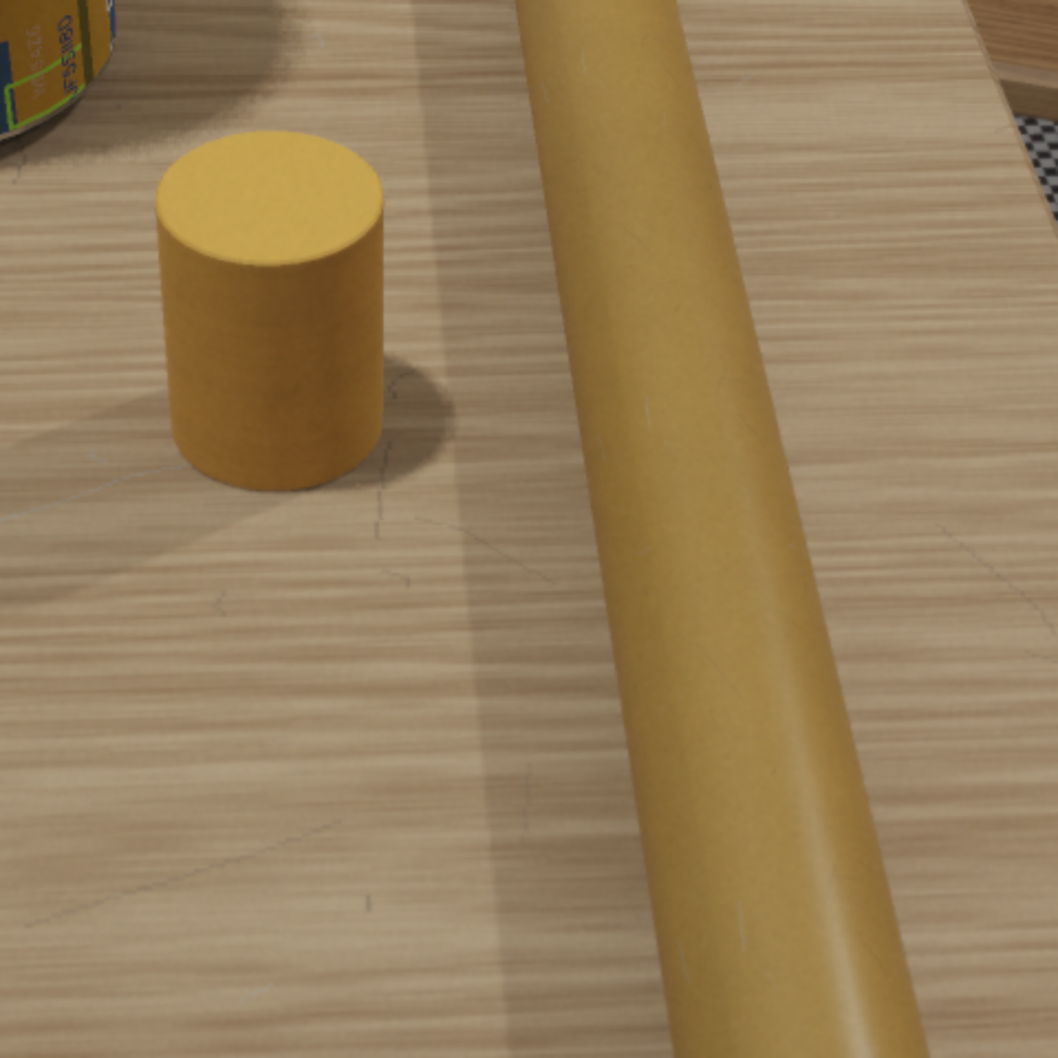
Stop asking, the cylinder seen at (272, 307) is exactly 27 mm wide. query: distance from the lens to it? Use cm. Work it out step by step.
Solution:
Actual size = 2.7 cm (as stated)
Opposite edges: (164, 310), (382, 310)
Size in pixels = 382 - 164 = 218 px
Focal length ≈ 2500 px
Depth = focal length × actual size / size in pixels = 2500 × 2.7 / 218 = 31.0 cm
